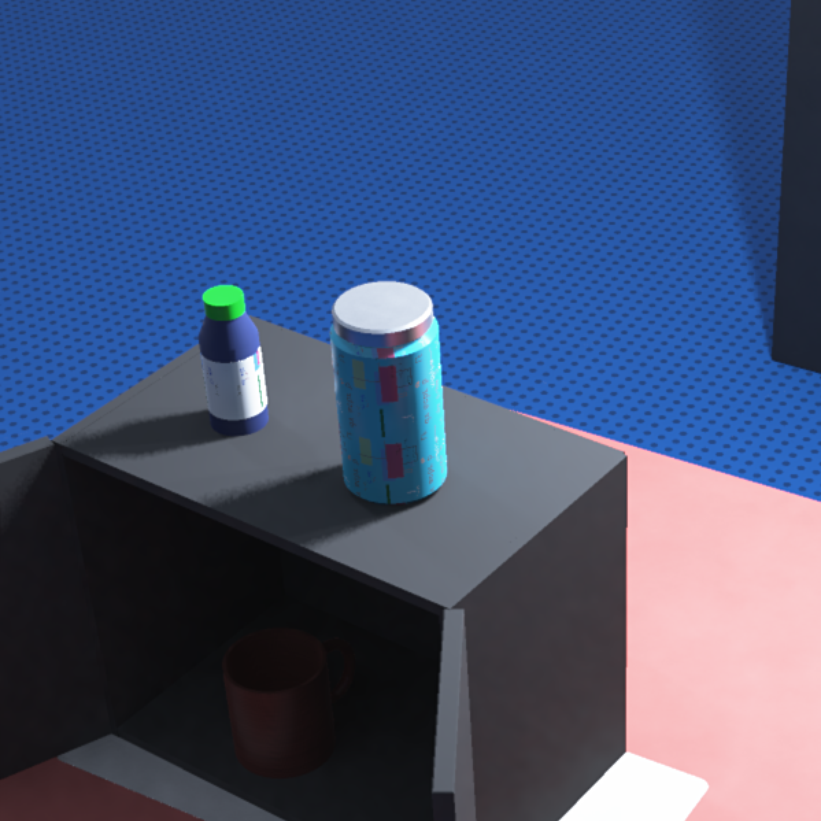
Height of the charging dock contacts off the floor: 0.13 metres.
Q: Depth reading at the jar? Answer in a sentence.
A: The jar is at a depth of 1.49 metres.
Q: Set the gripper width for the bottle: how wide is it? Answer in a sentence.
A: For the bottle, the width is 0.05 metres.
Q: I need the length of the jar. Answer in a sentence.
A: The span of the jar along its longest direction is 0.16 metres.
